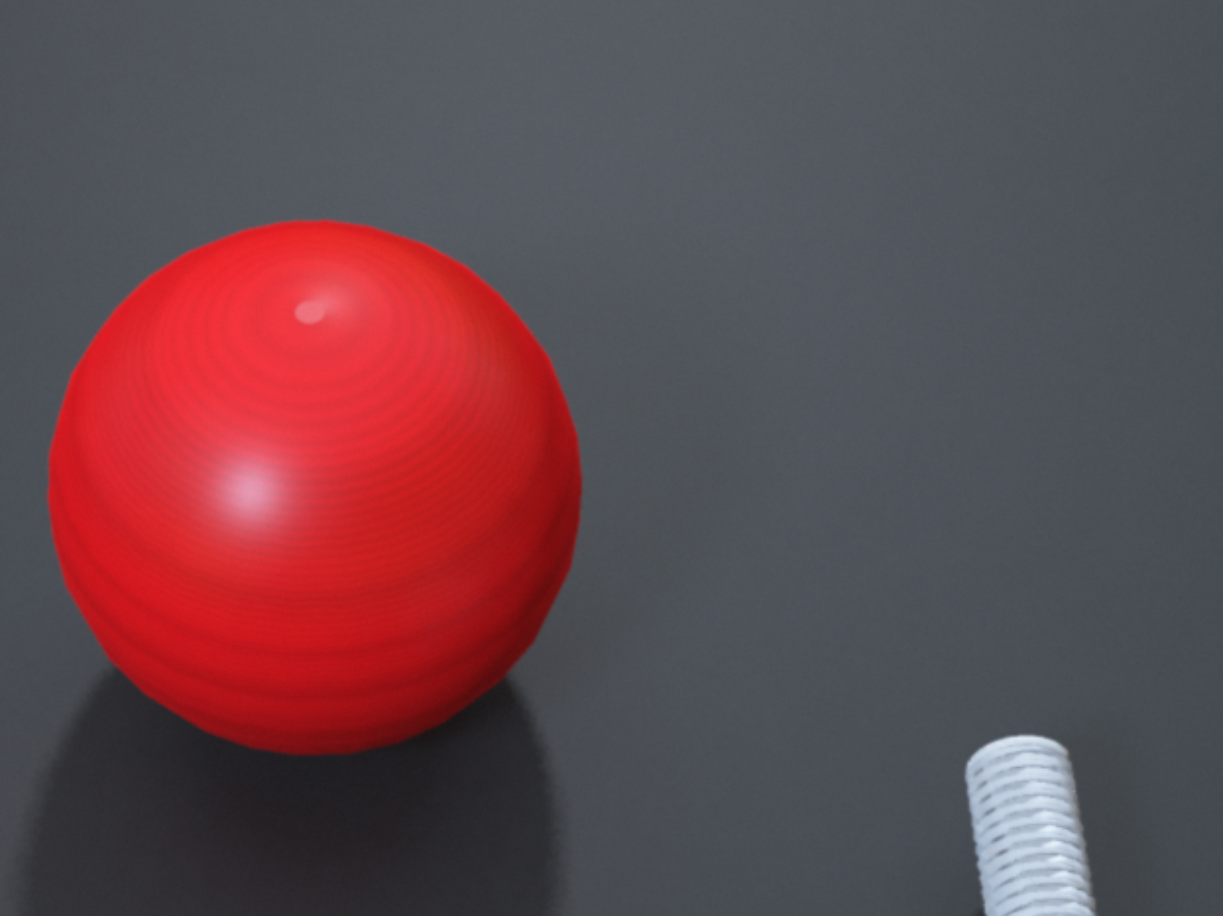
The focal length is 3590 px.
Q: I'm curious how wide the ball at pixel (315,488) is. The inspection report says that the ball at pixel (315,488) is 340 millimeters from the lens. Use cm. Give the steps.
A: Depth ≈ 34.0 cm (from the question)
Edges: (50, 487), (581, 487)
Size in pixels = 581 - 50 = 531 px
Physical size = depth × size in pixels / focal length = 34.0 × 531 / 3590 = 5.0 cm
